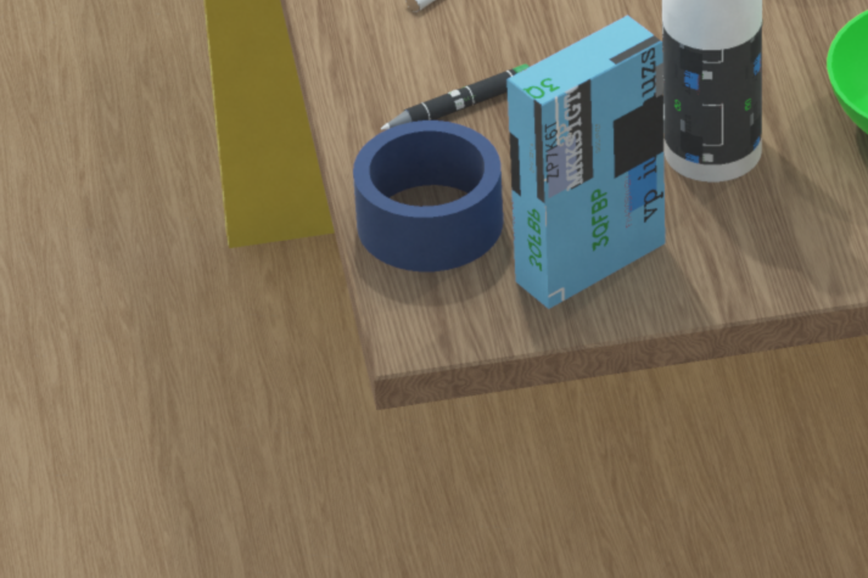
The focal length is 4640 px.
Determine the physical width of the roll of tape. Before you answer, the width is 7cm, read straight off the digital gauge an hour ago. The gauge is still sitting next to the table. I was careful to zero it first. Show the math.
Real span = 7.0 cm (your figure)
No estimate is needed, so the answer is 7.0 cm.
